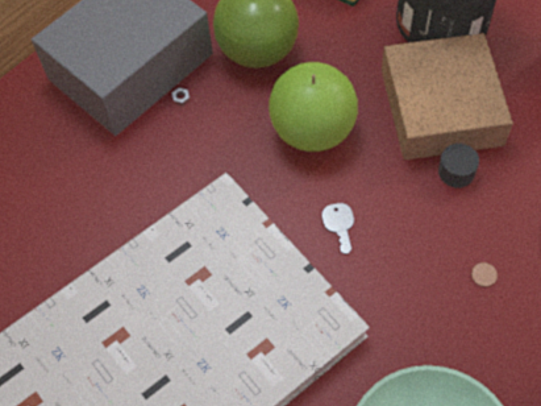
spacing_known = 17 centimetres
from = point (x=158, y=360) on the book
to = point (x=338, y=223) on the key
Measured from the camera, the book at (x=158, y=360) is 62 centimetres away.
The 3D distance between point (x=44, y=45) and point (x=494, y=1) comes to 36 centimetres.
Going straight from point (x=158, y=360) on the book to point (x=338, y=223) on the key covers 17 centimetres.
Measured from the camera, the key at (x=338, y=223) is 68 centimetres away.
